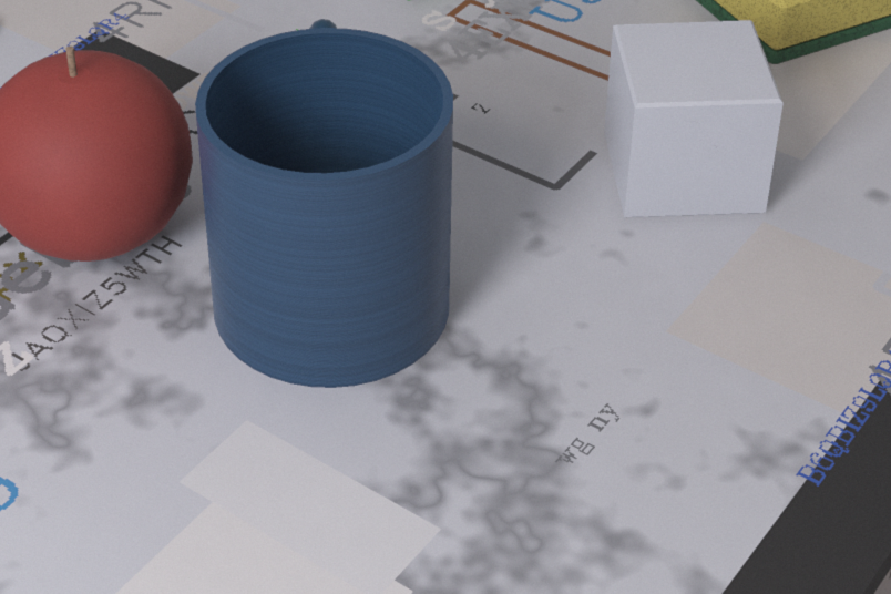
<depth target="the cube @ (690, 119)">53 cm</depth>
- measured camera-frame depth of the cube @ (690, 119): 53 cm
